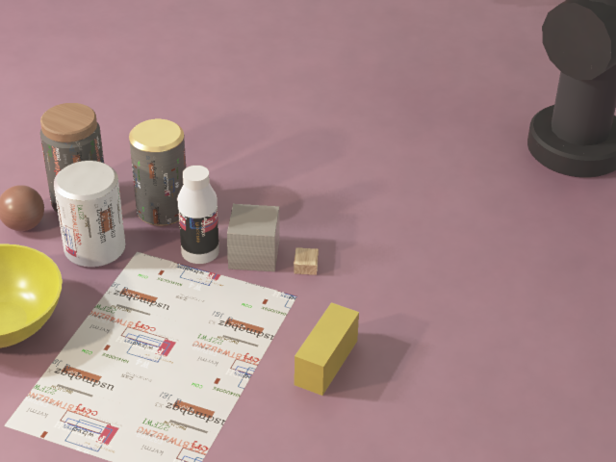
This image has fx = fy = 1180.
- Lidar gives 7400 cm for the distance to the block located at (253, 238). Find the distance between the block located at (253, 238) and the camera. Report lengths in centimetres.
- I think there's been a mix-up: it looks like 138 cm, not 7400 cm.
